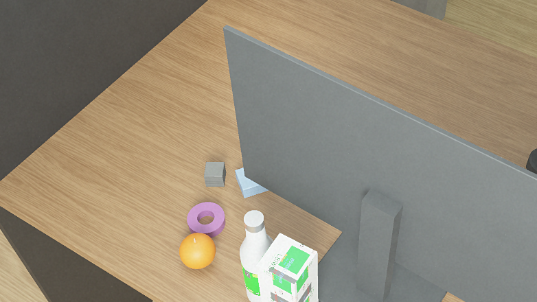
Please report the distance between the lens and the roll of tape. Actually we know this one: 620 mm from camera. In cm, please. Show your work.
Depth ~ 62.0 cm (given)
So the depth is 62.0 cm.
